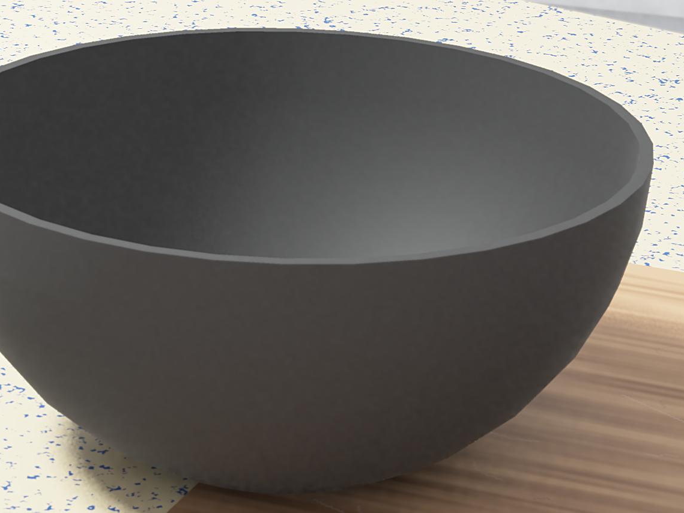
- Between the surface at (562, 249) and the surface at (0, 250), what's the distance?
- 0.112m
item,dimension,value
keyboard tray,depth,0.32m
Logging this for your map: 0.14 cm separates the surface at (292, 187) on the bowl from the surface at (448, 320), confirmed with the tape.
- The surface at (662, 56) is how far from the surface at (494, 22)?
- 0.06m
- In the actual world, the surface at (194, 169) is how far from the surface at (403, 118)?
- 0.051m
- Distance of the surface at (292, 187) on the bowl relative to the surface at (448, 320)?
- About 0.14m, going by the photo. Is 0.14 cm a typo?
